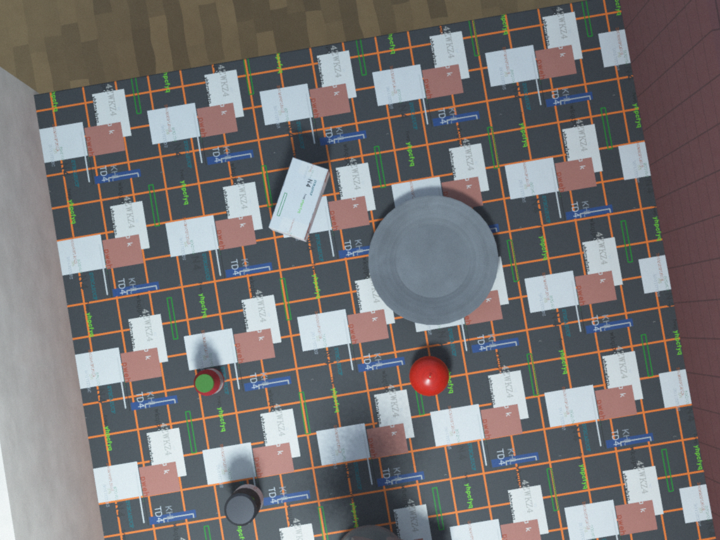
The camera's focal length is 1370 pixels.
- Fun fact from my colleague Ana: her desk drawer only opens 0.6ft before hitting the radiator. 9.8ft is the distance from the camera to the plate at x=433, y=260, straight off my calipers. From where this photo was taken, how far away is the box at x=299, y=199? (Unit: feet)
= 9.5
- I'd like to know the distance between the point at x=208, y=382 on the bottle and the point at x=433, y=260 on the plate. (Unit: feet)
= 1.8
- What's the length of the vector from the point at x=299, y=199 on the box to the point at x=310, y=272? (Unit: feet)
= 0.6
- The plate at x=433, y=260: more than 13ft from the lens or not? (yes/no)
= no
